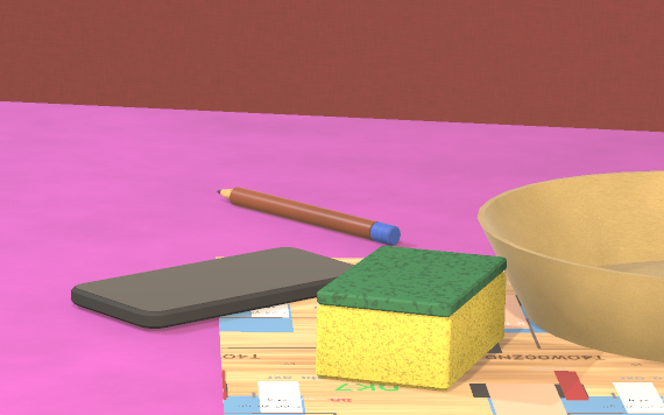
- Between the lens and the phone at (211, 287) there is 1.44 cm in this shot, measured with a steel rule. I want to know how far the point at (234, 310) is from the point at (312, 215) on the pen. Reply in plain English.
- 0.19 meters or so.
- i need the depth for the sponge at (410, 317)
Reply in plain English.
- Roughly 1.3 meters from the viewpoint.
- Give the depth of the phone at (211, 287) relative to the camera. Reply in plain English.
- I think there's been a mix-up: it looks like 1.44 meters, not 1.44 cm.
